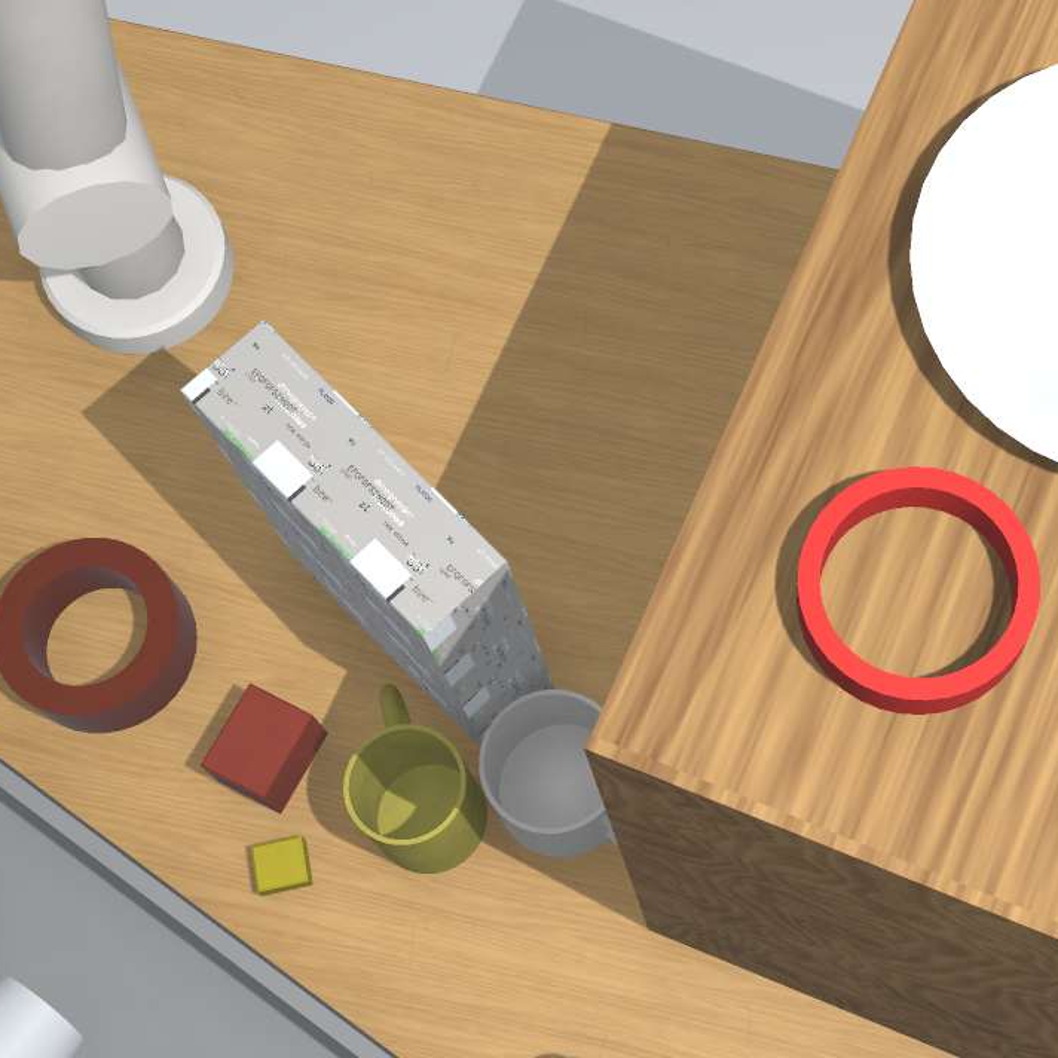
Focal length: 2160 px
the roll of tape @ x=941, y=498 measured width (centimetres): 9.2
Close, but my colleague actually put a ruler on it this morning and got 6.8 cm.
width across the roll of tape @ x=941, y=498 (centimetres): 6.8
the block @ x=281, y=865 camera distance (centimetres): 96.1
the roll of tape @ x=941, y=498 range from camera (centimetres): 62.3
